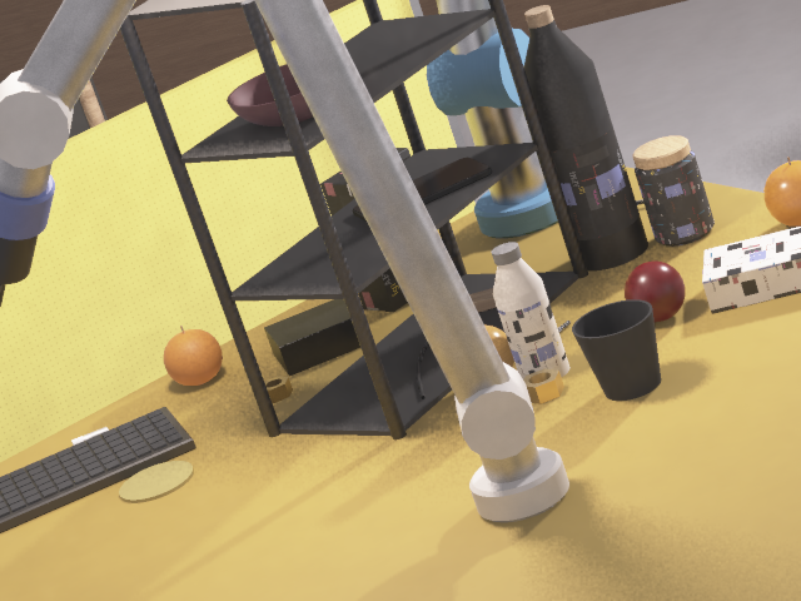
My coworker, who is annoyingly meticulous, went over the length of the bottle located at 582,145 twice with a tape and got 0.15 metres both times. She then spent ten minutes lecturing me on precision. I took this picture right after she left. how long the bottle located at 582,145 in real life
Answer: 0.15 metres.
